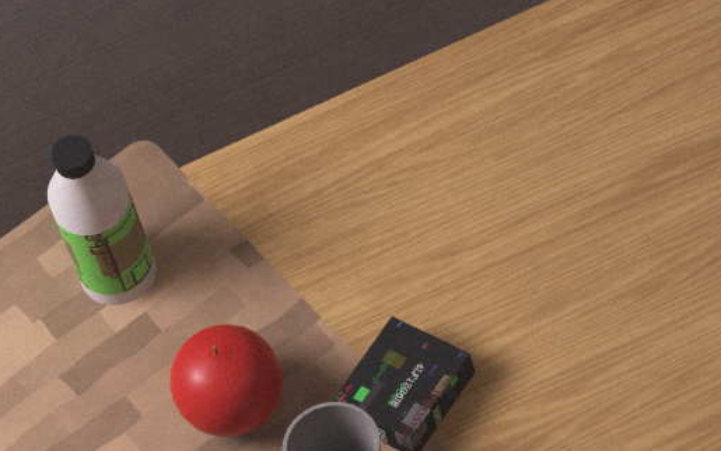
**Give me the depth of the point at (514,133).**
3.14m

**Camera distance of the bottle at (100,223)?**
3.02m

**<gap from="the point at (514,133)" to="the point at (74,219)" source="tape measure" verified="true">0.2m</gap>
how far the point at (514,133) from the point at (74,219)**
0.2m

